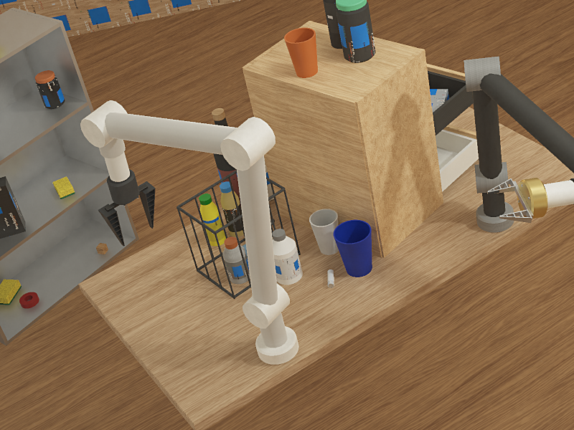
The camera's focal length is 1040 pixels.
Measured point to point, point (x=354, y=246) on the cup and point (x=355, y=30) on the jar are 0.48 metres apart.
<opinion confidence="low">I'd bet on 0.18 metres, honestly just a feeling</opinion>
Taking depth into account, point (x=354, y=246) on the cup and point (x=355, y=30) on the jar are 0.48 metres apart.
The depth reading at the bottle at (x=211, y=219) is 2.55 metres.
